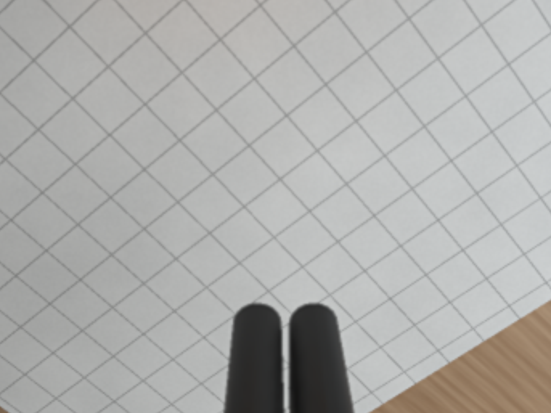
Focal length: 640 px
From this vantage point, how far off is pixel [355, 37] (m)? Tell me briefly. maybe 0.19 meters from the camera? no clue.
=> The camera is 0.13 meters from pixel [355, 37].
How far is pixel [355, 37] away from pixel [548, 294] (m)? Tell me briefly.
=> About 0.08 meters apart.
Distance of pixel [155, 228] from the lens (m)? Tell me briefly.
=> Its depth is about 0.15 meters.
